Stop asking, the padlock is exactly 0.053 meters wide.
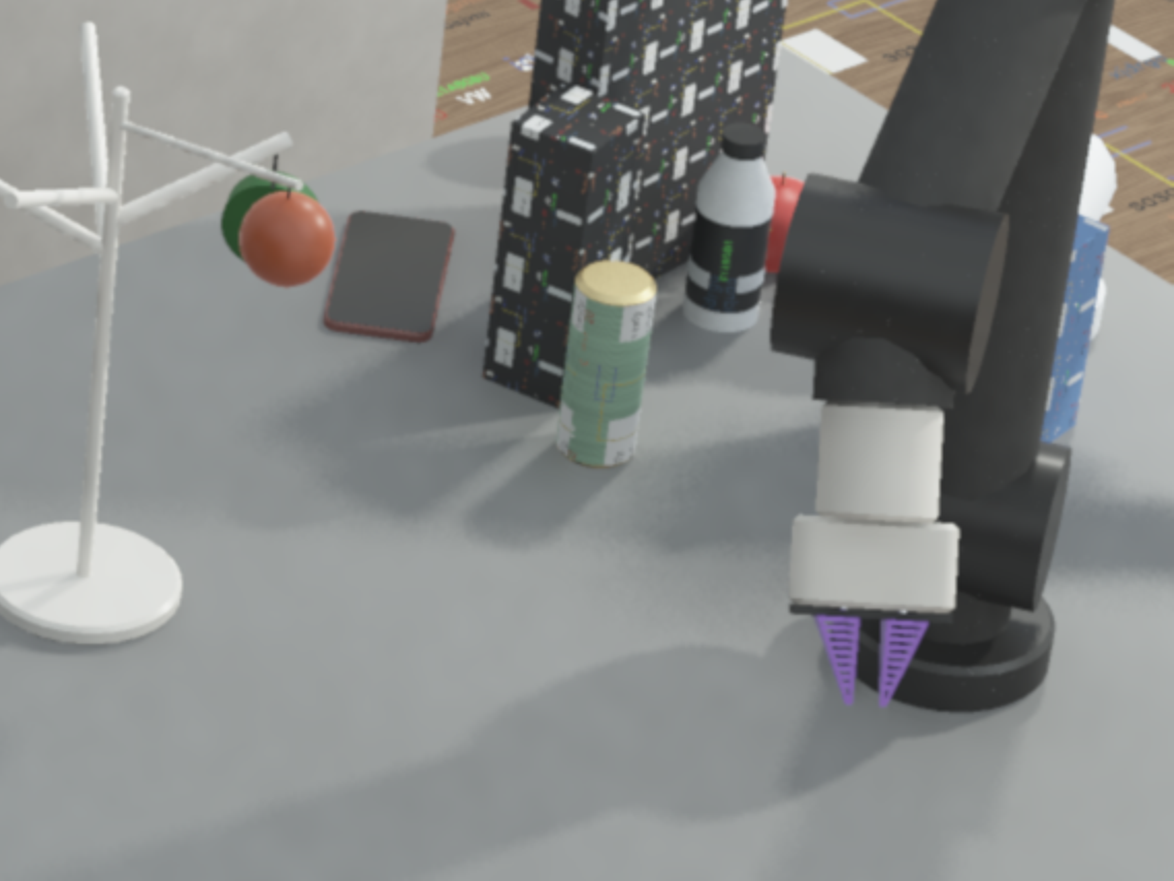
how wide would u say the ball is about 0.05 meters
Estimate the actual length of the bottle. about 0.15 meters
